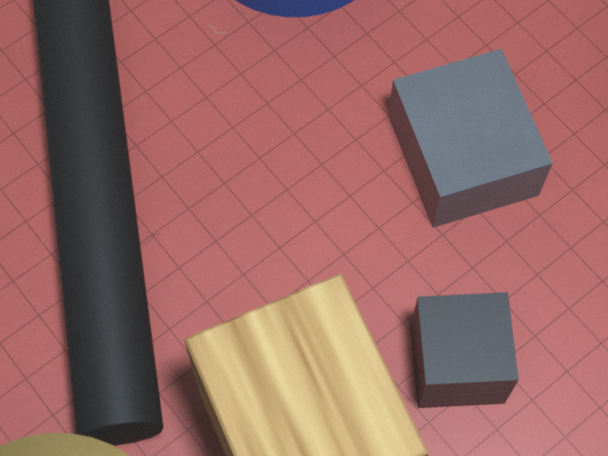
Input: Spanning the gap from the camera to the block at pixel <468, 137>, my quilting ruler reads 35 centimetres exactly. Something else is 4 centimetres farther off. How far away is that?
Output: Going by the figure you gave, it's 39 centimetres.
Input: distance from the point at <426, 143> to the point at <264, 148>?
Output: I get 5.2 centimetres.
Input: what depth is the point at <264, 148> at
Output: The depth is 37.3 centimetres.
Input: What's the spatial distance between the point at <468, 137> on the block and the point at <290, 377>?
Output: It comes to 9.7 centimetres.
